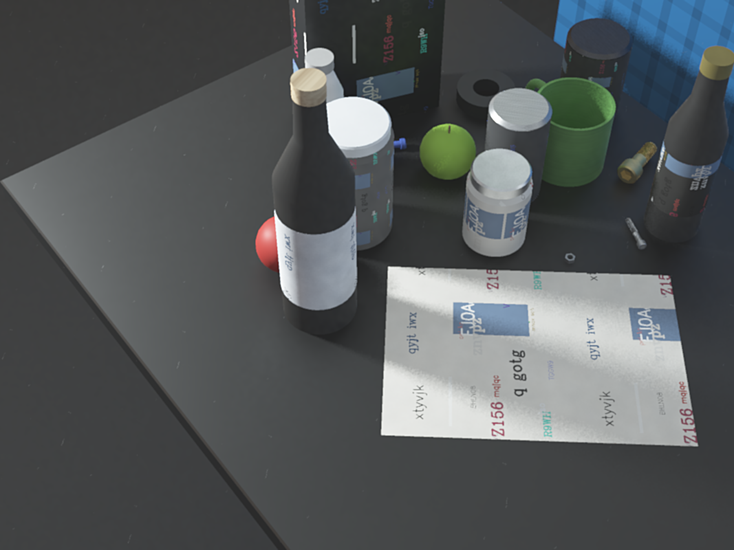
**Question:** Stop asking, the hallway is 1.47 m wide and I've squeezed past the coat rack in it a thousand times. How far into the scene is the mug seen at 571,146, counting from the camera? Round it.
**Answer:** 1.26 m

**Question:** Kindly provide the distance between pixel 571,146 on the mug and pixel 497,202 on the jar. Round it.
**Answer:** 0.14 m

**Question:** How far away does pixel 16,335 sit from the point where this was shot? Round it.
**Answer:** 2.26 m

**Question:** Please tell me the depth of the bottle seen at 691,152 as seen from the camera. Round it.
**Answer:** 1.15 m

